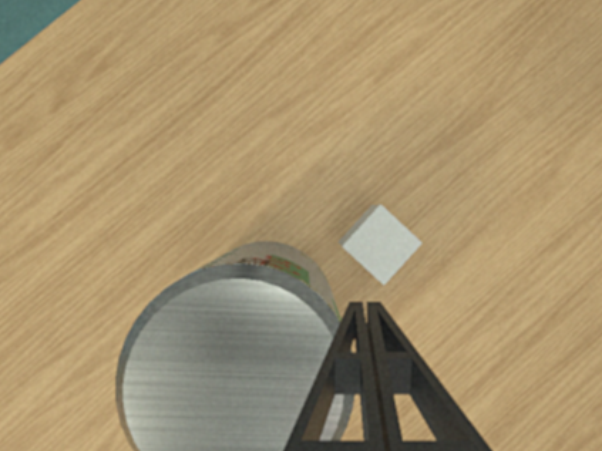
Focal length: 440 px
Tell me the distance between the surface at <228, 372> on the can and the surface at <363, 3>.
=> 20.7 centimeters
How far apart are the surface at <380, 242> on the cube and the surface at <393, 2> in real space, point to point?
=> 13.8 centimeters
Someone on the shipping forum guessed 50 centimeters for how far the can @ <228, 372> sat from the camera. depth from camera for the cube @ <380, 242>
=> 21.7 centimeters
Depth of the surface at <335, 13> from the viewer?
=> 24.1 centimeters
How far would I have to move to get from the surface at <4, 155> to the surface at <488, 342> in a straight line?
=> 28.5 centimeters
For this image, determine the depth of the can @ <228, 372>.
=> 13.7 centimeters
